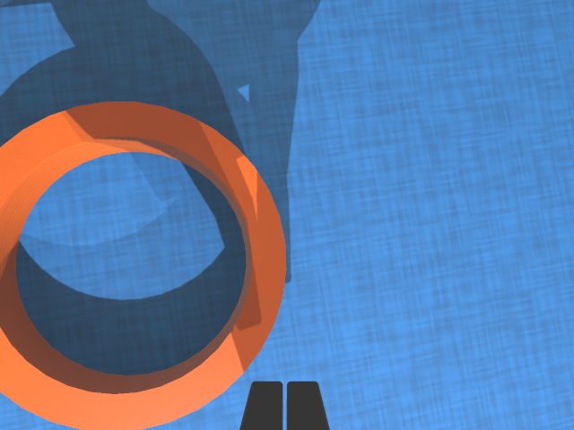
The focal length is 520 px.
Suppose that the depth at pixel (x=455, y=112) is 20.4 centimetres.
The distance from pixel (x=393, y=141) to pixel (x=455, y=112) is 2.8 centimetres.
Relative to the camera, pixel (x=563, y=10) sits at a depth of 21.5 centimetres.
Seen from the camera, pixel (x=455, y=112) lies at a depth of 20.4 centimetres.
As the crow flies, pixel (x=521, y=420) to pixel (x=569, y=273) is 6 centimetres.
